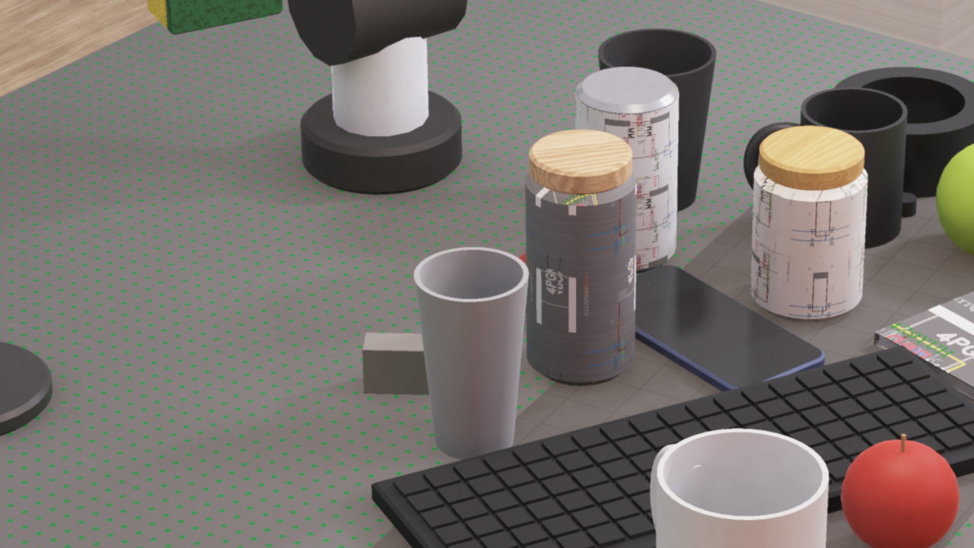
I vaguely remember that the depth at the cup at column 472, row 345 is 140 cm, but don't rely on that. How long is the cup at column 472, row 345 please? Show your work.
Distance ≈ 183.5 cm
Edge pixels: (467, 247), (494, 450)
Size in pixels = √((494 - 467)² + (450 - 247)²) = 205 px
Focal length ≈ 3120 px
Real size = distance · size in pixels / focal length = 183.5 · 205 / 3120 = 12.1 cm
